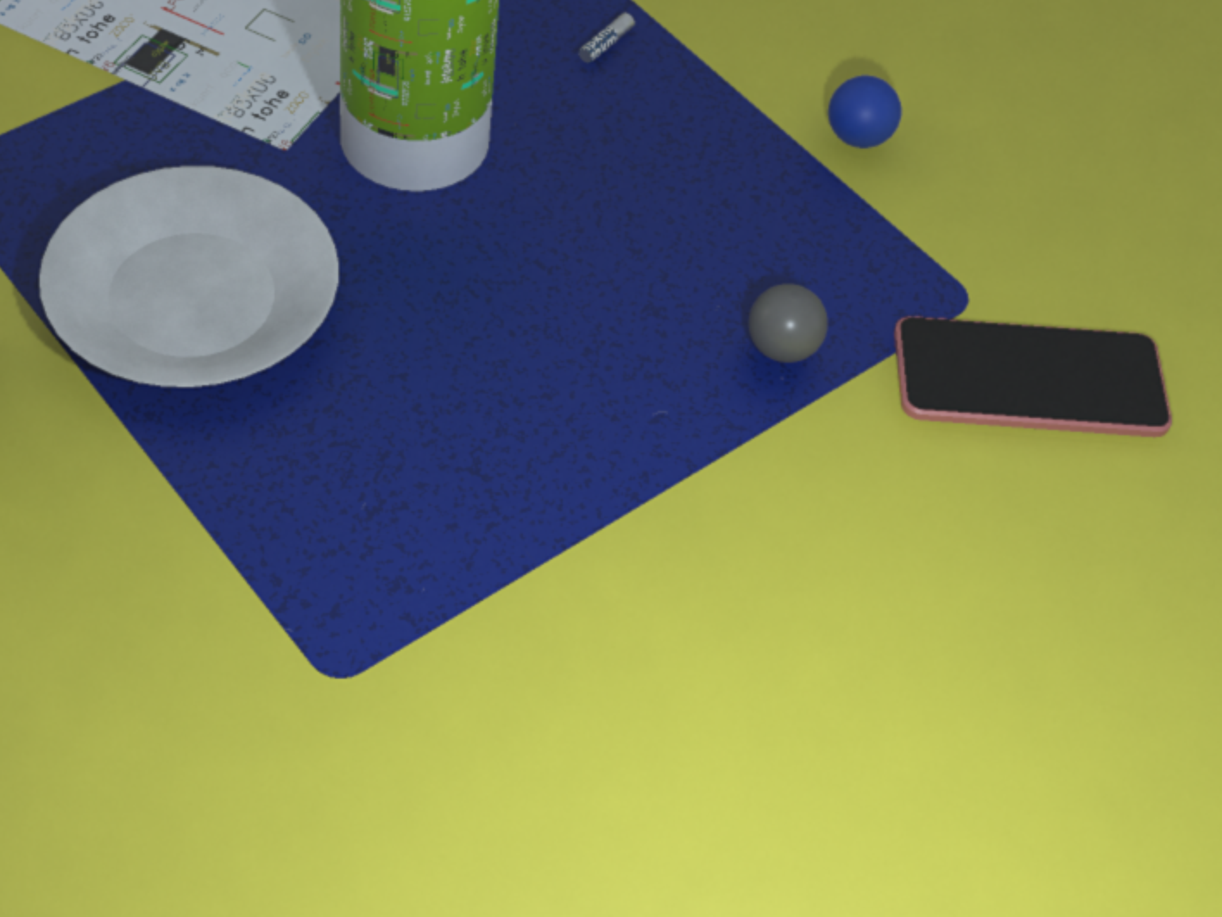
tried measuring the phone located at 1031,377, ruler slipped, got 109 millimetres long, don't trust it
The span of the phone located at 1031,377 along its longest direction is 142 millimetres.
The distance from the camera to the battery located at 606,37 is 1306 millimetres.
